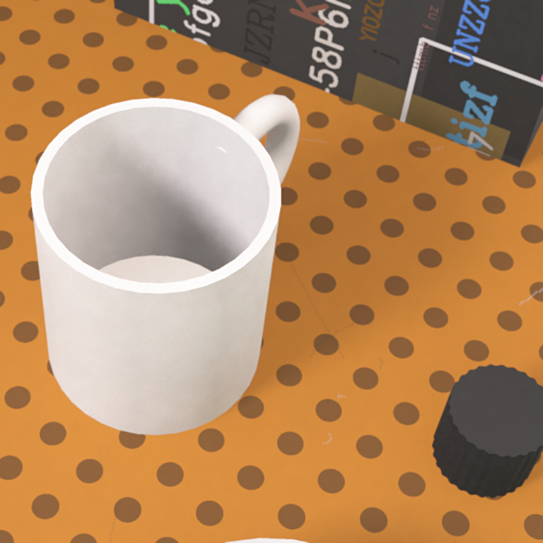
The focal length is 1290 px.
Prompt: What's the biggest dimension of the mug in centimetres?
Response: close to 10.1cm

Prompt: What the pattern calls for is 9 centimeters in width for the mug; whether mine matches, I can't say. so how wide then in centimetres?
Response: About 6.4cm.

